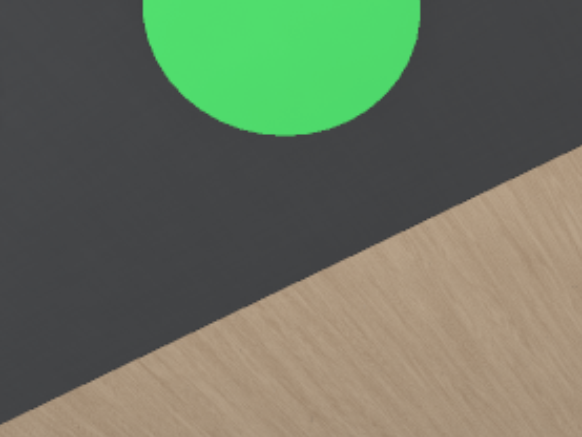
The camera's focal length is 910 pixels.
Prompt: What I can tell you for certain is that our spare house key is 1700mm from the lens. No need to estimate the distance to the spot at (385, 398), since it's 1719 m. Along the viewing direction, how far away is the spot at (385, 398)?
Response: 1719 m can't be right. It looks like about 1719mm.

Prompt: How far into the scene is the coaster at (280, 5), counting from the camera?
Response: 278mm.

